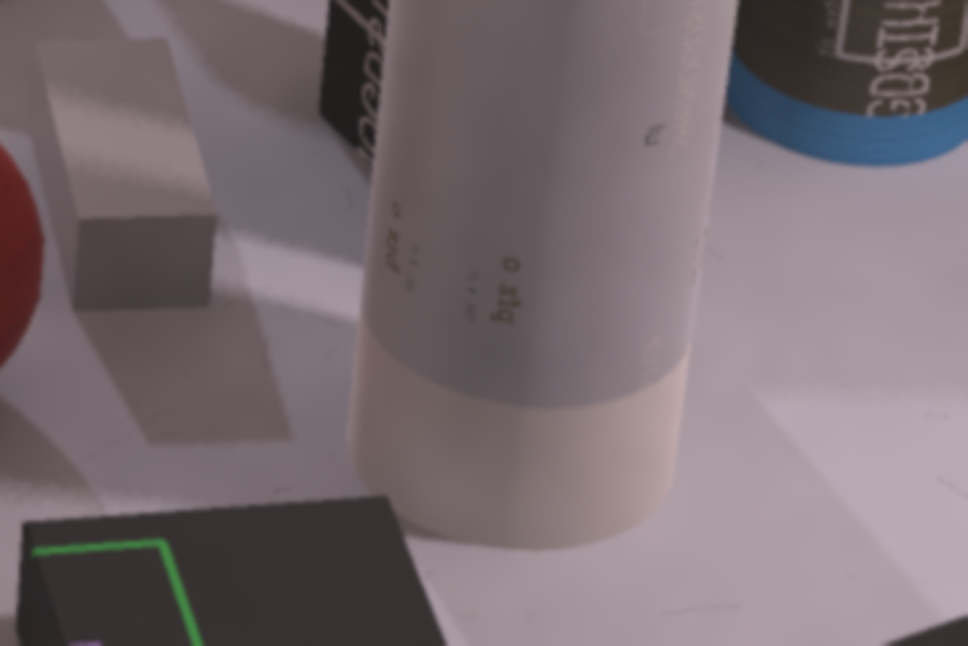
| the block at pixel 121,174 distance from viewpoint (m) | 1.45 |
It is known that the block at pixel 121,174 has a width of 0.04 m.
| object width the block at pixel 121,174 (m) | 0.04 |
